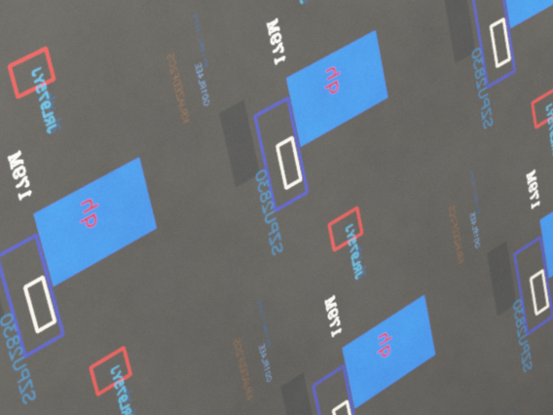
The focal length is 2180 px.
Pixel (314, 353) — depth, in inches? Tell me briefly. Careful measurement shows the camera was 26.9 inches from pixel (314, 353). 26.9 inches from the camera.
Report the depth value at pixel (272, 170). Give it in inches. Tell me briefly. Depth: 25.7 inches.
